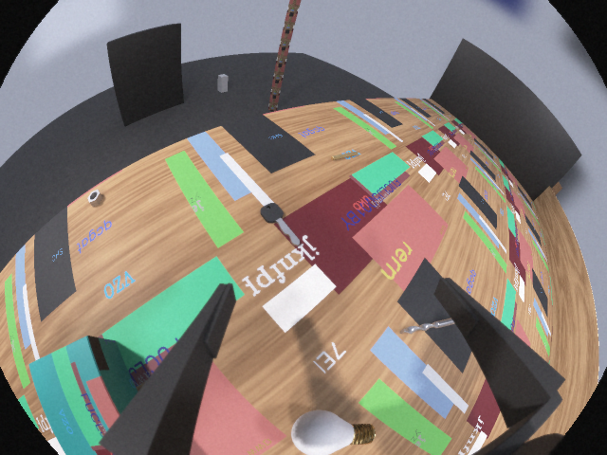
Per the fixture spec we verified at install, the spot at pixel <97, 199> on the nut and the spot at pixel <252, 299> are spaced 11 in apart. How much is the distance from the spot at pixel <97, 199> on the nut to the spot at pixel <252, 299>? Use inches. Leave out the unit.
11

